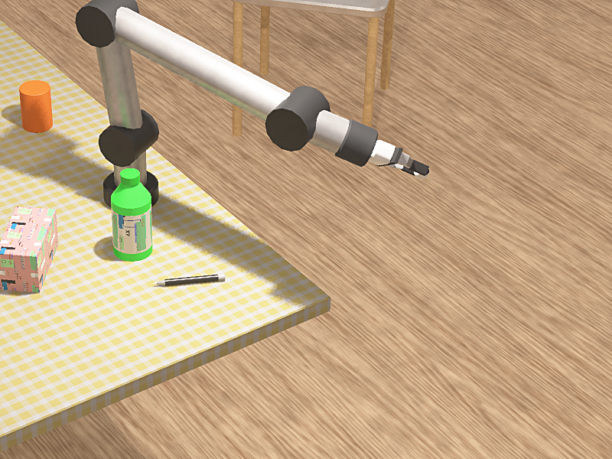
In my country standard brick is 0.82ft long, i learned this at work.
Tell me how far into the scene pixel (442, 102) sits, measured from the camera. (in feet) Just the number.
15.2
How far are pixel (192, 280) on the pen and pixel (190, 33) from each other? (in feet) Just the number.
8.9
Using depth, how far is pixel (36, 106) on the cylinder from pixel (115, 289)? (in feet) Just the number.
1.6
